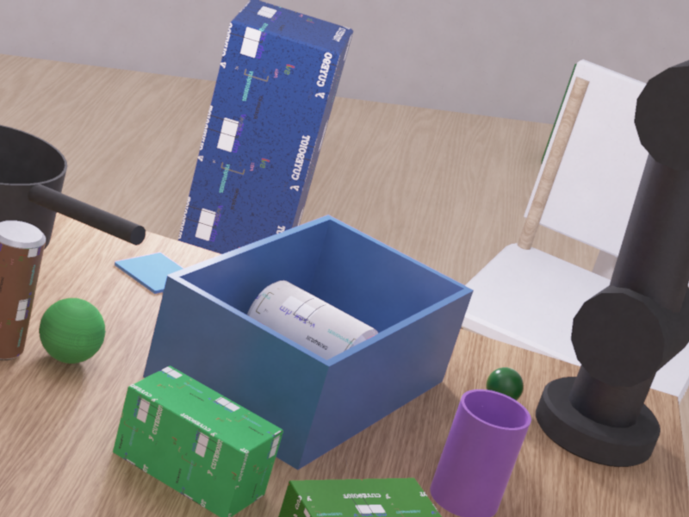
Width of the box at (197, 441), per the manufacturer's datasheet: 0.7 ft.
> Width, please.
0.7 ft
